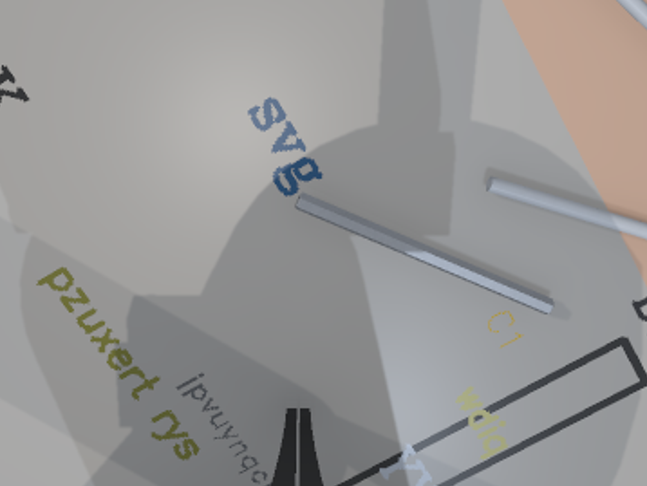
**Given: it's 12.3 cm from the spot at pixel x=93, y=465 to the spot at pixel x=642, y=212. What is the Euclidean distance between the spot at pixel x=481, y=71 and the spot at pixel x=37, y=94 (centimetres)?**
About 8.1 cm

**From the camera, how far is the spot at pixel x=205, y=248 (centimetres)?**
About 13.3 cm

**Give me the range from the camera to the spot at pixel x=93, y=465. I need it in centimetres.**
About 14.9 cm

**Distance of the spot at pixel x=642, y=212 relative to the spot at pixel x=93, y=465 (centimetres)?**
12.3 cm

